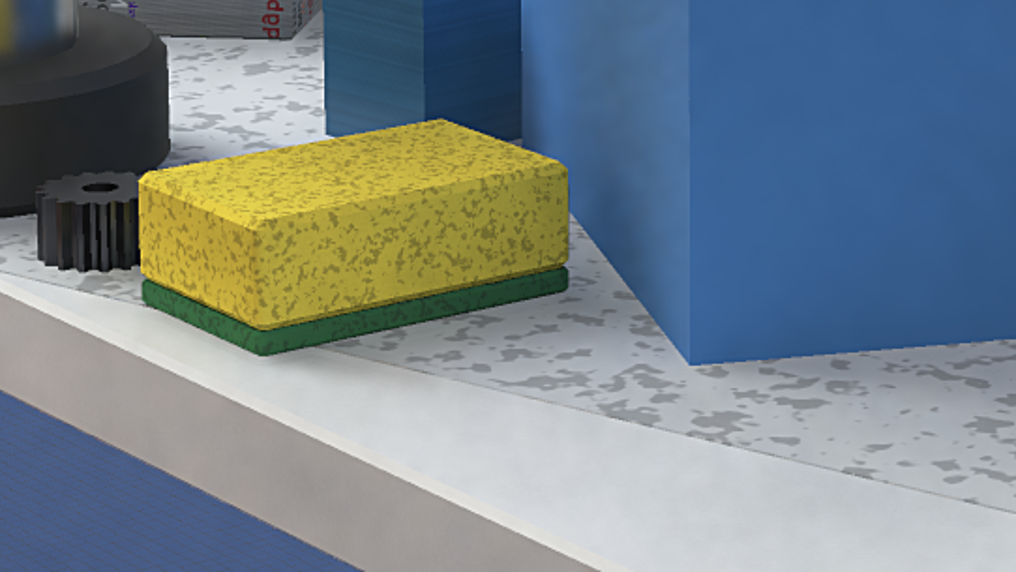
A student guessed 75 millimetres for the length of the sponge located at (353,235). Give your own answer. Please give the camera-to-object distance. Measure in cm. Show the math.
Actual size ≈ 10.2 cm
Opposite edges: (145, 275), (567, 198)
Size in the image = √((567 − 145)² + (275 − 198)²) = 429 px
Focal length ≈ 4340 px
Depth = focal length × actual size / size in the image = 4340 × 10.2 / 429 = 103.2 cm
